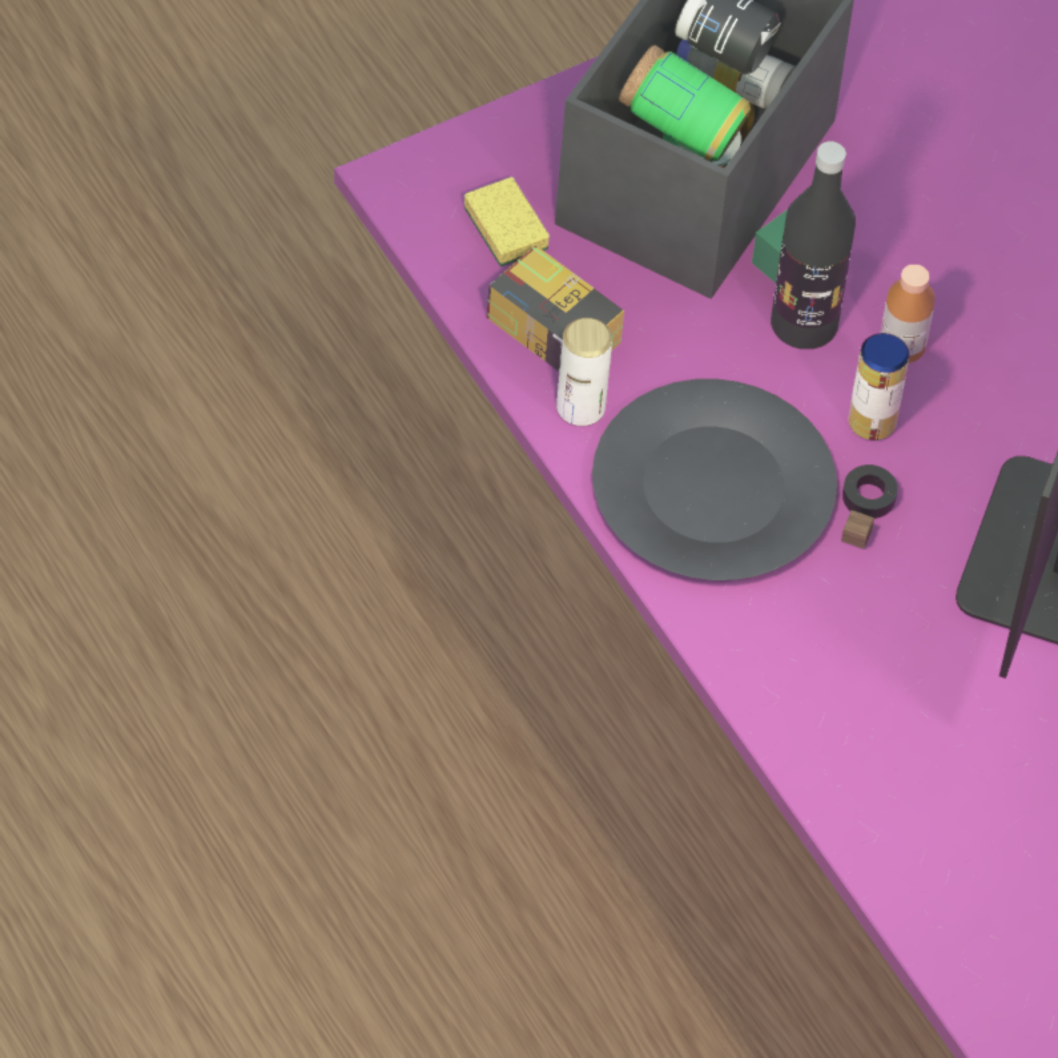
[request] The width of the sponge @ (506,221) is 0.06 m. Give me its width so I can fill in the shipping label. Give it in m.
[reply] 0.06 m.
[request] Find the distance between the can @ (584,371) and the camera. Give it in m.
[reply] About 4.75 m.
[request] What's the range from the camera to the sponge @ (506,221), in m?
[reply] About 4.94 m.
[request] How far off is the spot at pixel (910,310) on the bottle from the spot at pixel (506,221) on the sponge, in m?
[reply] About 0.43 m.
